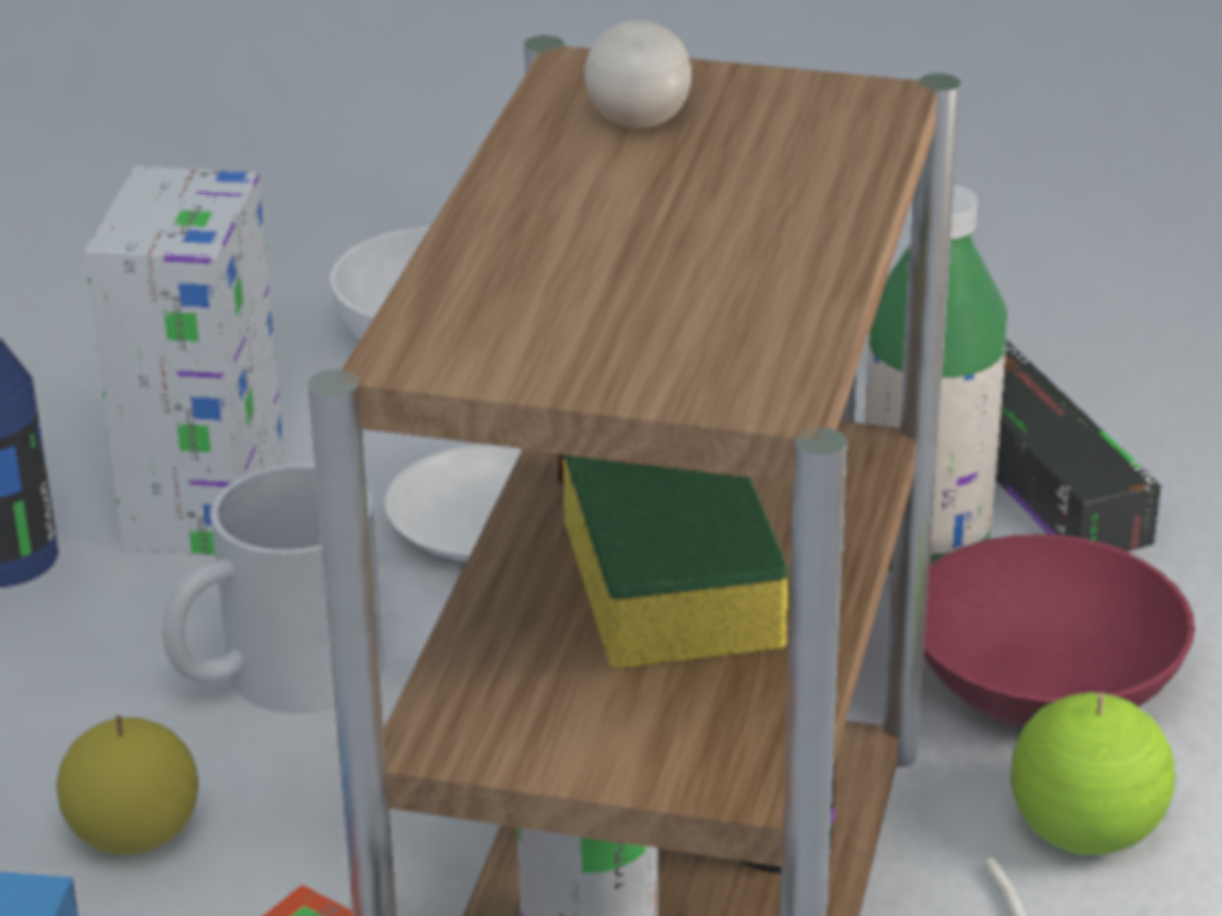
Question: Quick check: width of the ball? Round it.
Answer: 0.04 m

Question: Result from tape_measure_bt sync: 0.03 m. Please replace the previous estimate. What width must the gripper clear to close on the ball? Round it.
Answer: According to the information above, 0.03 m.

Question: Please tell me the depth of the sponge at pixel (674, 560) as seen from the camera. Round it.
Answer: It's 0.8 m away.

